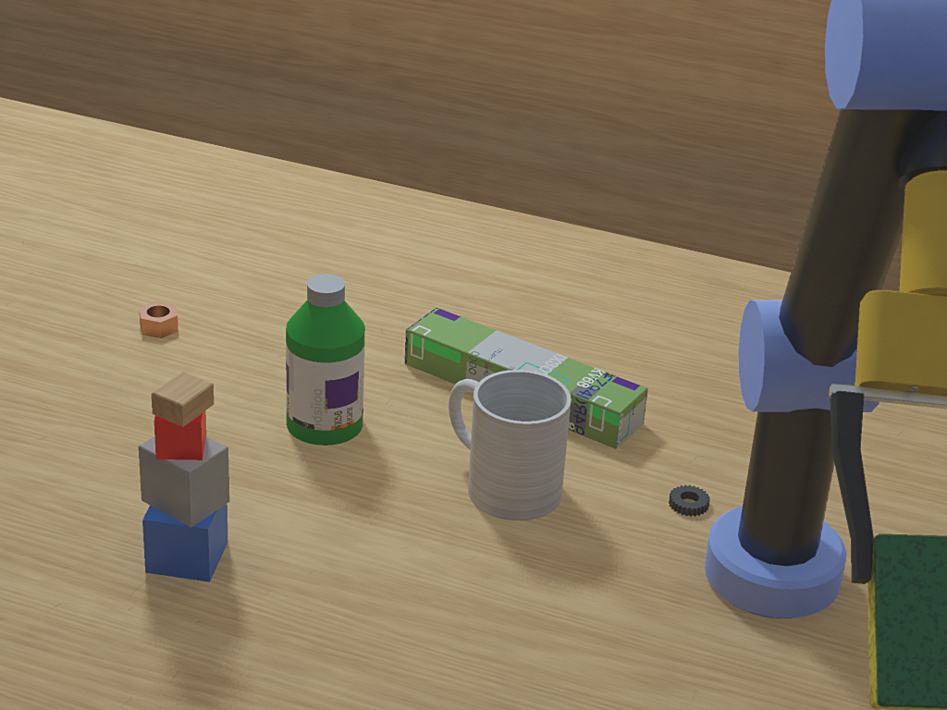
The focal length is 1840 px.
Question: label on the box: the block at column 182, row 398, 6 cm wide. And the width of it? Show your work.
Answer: True size = 6.0 cm (from the question)
No estimate is needed, so the answer is 6.0 cm.
